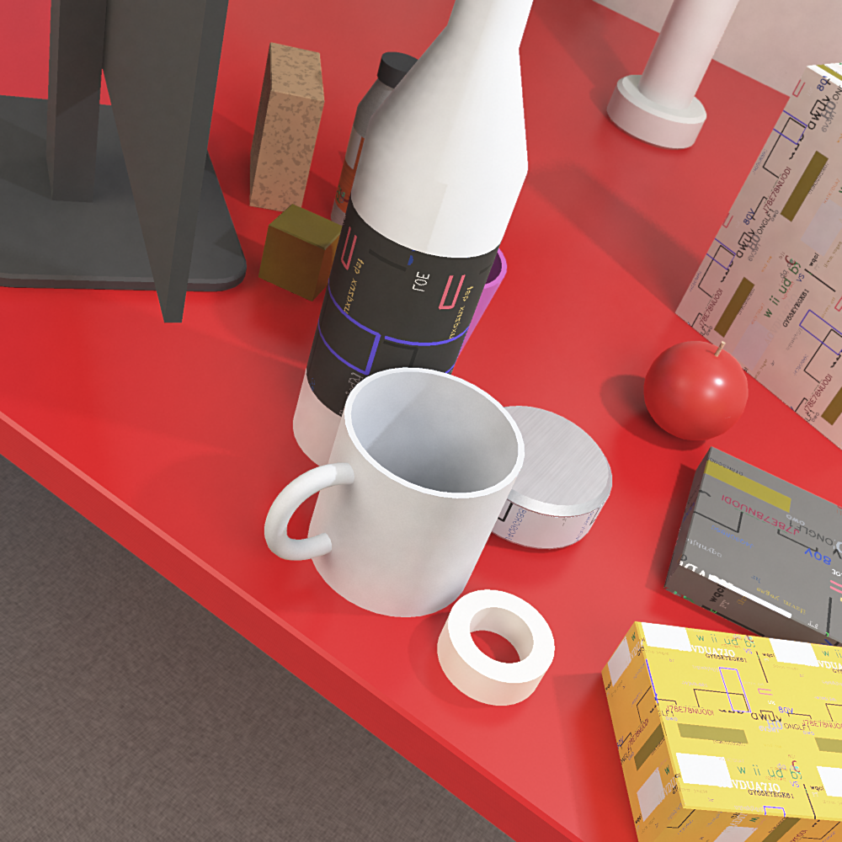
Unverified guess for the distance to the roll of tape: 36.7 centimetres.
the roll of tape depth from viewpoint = 46.5 centimetres
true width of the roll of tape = 5.1 centimetres
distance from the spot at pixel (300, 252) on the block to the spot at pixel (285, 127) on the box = 10.4 centimetres
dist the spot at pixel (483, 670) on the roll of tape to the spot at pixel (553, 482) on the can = 12.3 centimetres
